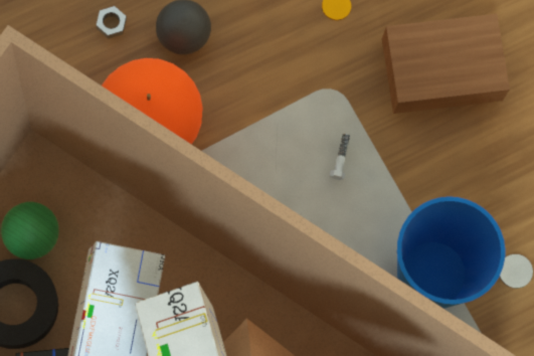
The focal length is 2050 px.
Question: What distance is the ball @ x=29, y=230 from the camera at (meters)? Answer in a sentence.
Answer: I'd estimate 1.4 m.

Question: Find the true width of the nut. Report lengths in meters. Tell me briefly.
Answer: 0.02 m or so.

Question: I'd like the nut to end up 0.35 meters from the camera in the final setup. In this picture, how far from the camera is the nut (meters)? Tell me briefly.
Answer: Approximately 1.48 m.

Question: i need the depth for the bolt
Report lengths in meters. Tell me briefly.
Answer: Approximately 1.46 m.

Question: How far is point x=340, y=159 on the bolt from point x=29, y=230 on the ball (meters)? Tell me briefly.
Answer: 0.23 m

